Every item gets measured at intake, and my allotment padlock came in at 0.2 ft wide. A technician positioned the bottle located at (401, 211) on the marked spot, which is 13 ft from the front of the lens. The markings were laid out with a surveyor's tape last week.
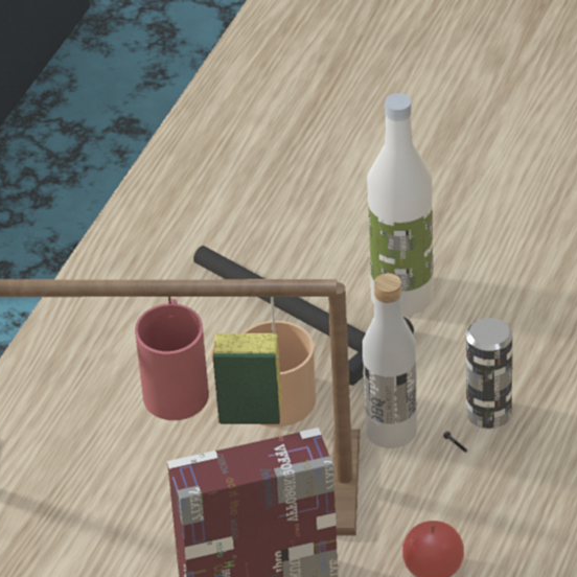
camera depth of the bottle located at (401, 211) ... 13 ft
